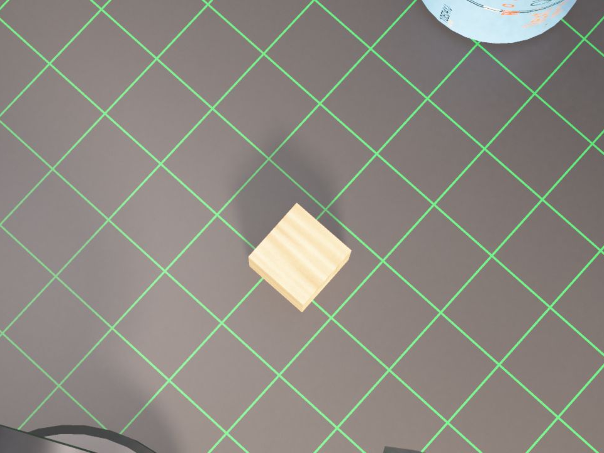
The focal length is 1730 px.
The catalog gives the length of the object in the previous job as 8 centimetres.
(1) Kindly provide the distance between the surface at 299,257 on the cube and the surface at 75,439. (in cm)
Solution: Looks like 12.4 centimetres.
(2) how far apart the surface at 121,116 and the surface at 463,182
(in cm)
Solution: Straight line: 16 centimetres.
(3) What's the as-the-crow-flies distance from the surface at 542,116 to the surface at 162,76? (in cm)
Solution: My estimate is 17.6 centimetres.
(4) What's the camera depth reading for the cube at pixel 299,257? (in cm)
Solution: About 75.2 centimetres.
